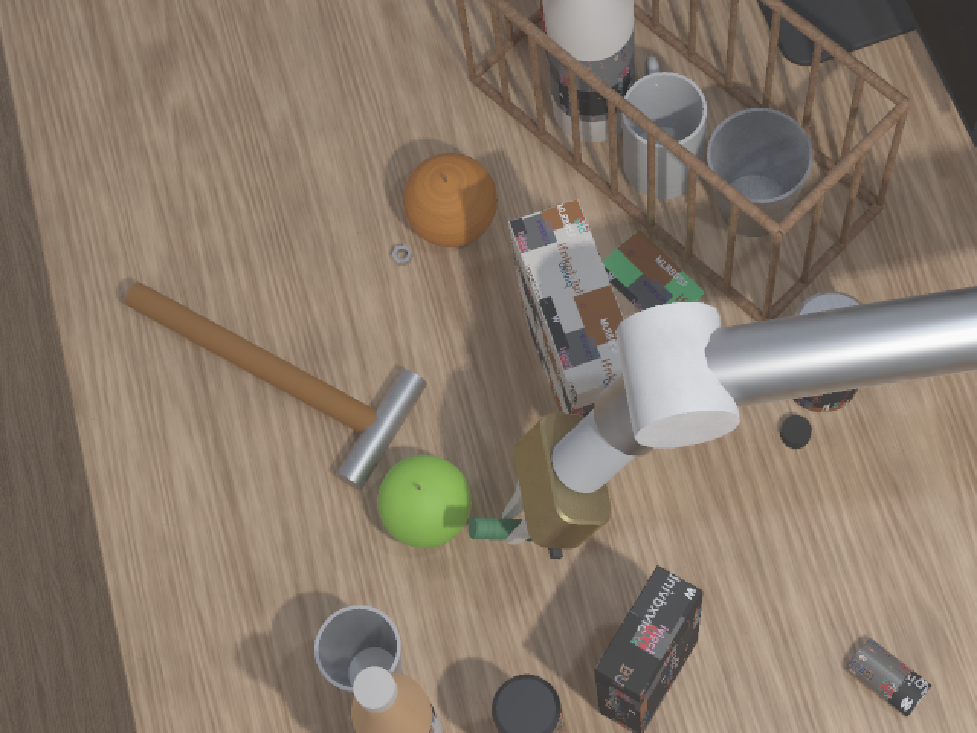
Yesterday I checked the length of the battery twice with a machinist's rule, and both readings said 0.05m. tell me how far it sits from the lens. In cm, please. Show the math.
Physical span: about 5.0 cm (from the question)
Opposite edges: (857, 652), (919, 701)
Apparent span = sqrt((919 - 857)^2 + (701 - 652)^2) = 79 px
Focal length: about 1940 px
Distance from the camera = focal length * physical span / apparent span = 1940 * 5.0 / 79 = 122.8 cm
